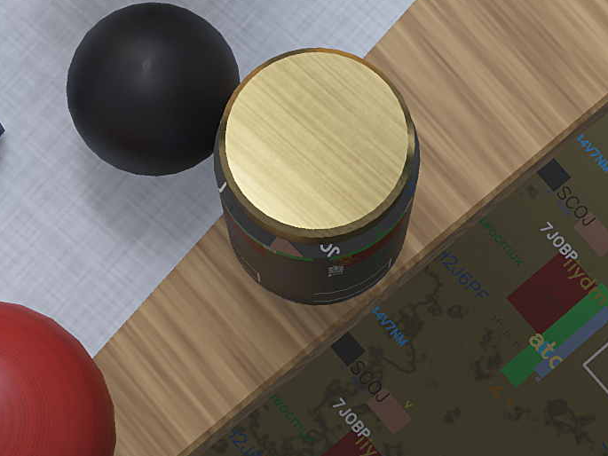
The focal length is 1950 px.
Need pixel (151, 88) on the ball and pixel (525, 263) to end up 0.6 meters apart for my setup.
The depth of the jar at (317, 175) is 0.55 meters.
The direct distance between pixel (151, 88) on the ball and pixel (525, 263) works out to 0.94 meters.
